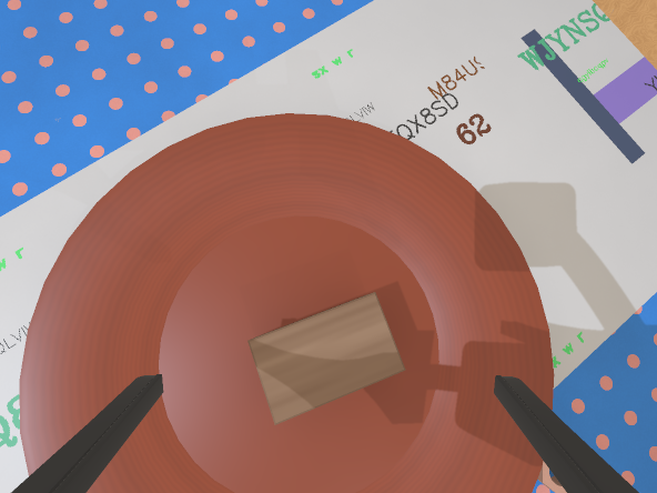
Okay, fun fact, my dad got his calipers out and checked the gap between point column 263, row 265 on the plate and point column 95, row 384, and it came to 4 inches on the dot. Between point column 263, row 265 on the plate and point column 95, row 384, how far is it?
Straight-line distance, point column 263, row 265 on the plate to point column 95, row 384: 4 inches.
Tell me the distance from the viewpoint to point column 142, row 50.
The distance between the lens and point column 142, row 50 is 9.5 inches.
